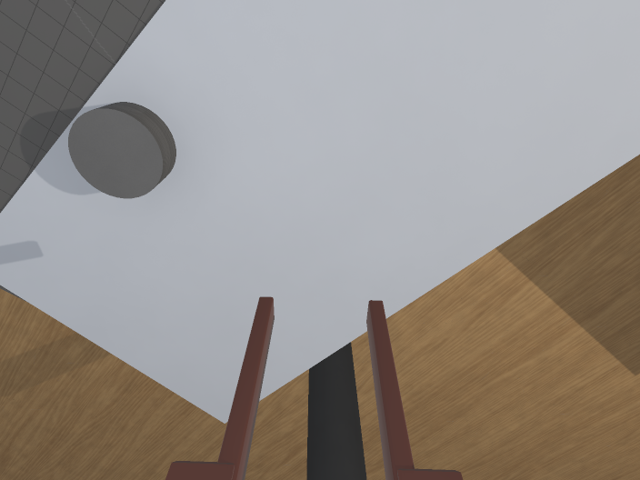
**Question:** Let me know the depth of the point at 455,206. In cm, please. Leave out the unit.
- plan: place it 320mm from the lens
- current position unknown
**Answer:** 27

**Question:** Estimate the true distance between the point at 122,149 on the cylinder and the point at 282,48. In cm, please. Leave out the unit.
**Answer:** 11.3

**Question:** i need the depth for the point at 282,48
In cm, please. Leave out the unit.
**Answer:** 22

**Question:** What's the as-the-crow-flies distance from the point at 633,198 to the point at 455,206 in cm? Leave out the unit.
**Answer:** 112

